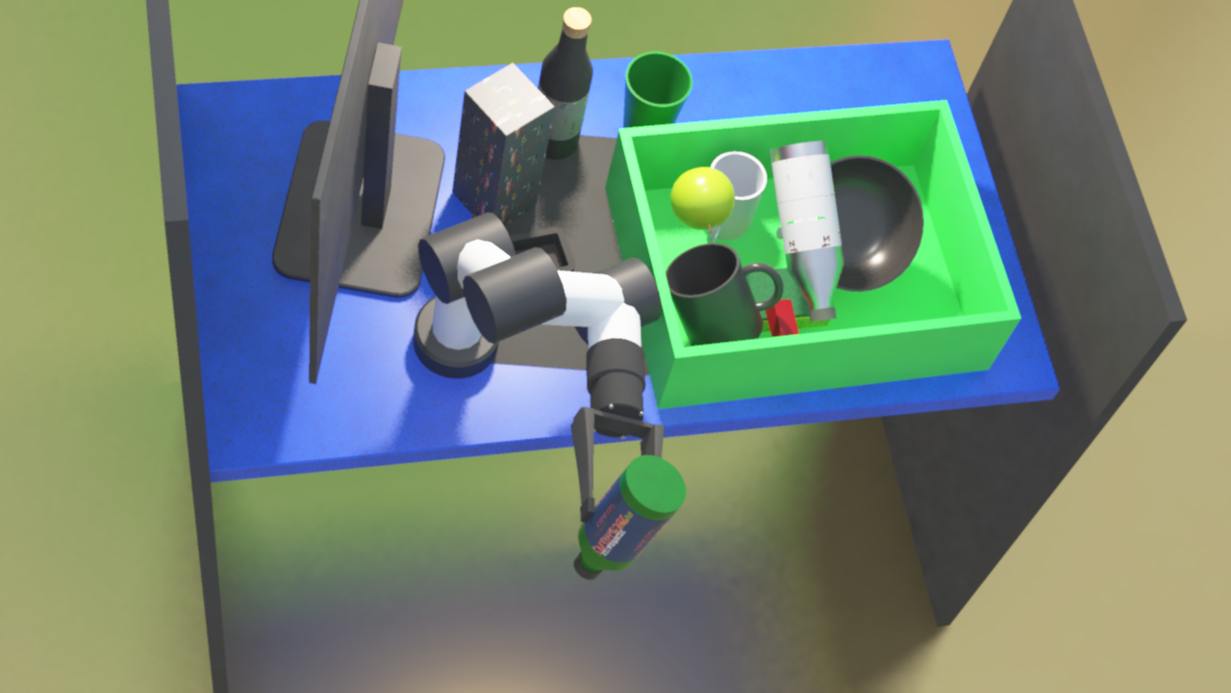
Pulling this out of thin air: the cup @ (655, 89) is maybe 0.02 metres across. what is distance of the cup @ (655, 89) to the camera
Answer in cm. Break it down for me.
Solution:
Real size ~ 8.1 cm
Edge pixels: (625, 90), (690, 90)
Size in pixels = 690 - 625 = 65 px
Focal length ~ 1980 px
Distance from the camera = focal length * real size / size in pixels = 1980 * 8.1 / 65 = 246.7 cm
